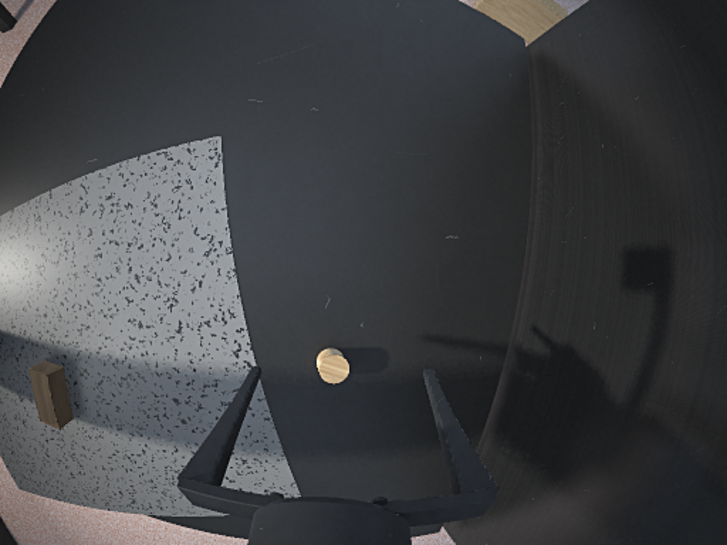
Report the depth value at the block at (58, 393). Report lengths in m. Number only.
0.161
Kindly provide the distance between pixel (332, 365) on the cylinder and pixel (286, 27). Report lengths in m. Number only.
0.341
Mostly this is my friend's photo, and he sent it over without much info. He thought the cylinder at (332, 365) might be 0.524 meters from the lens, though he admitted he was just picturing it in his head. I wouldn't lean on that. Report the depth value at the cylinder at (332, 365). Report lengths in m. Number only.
0.229
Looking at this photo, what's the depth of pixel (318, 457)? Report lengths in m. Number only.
0.248
